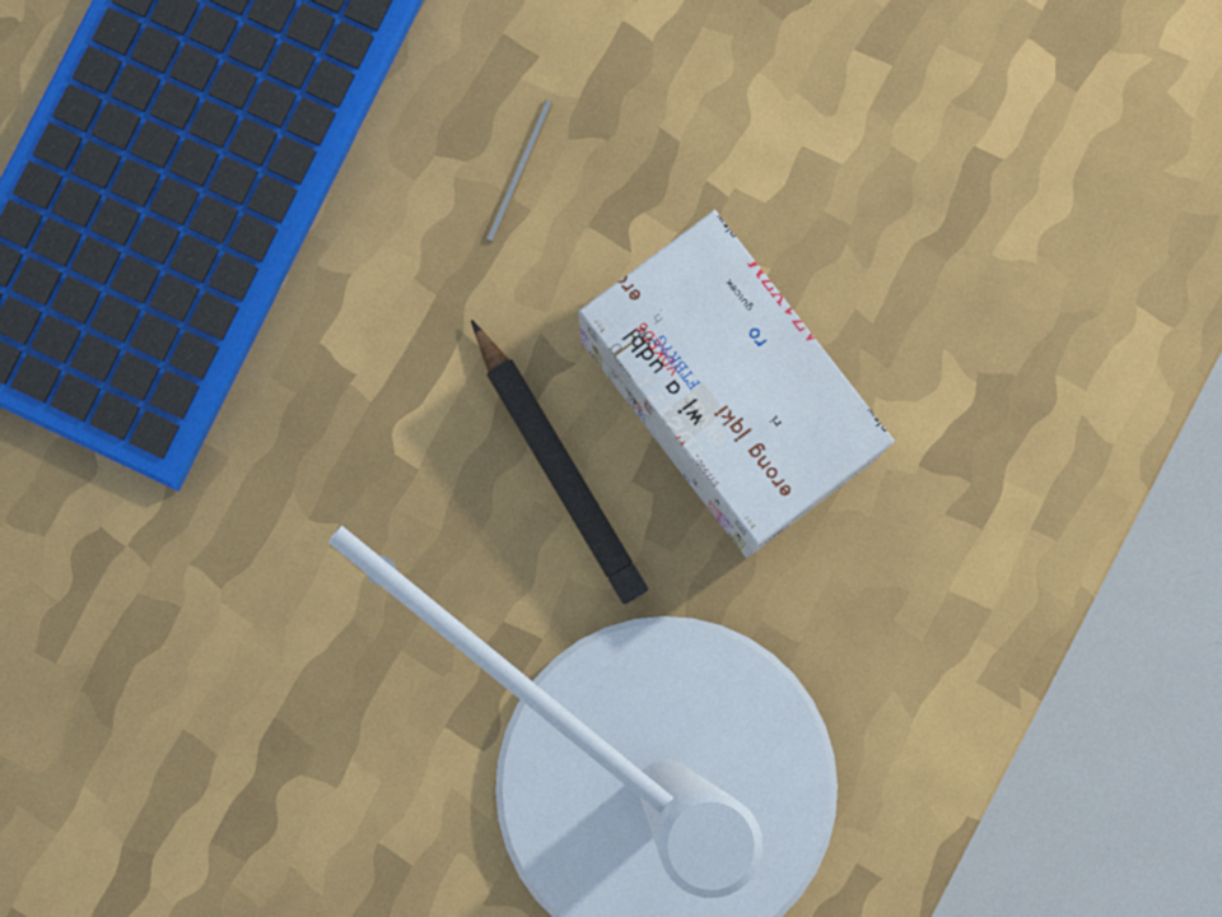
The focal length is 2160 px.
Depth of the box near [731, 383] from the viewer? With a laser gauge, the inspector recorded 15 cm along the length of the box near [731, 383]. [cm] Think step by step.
True size ≈ 15.0 cm (as stated)
Edges: (641, 265), (822, 501)
Size in pixels = √((822 - 641)² + (501 - 265)²) = 297 px
Distance from the camera = focal length × true size / size in pixels = 2160 × 15.0 / 297 = 109.1 cm
